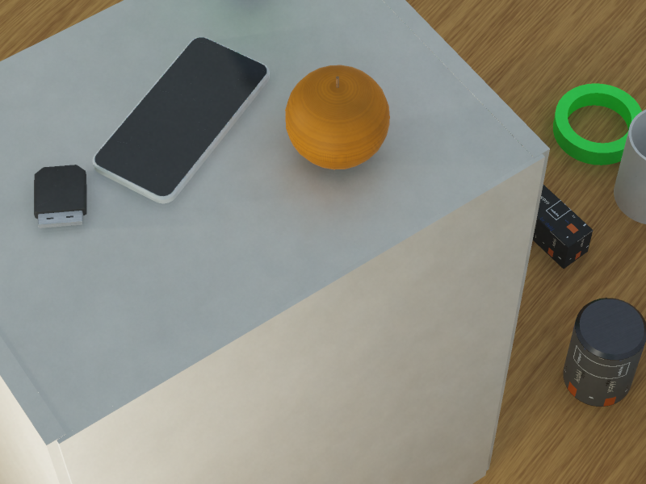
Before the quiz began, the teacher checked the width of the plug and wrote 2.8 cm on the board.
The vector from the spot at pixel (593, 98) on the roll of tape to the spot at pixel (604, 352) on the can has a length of 31.3 cm.
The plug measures 2.8 cm across.
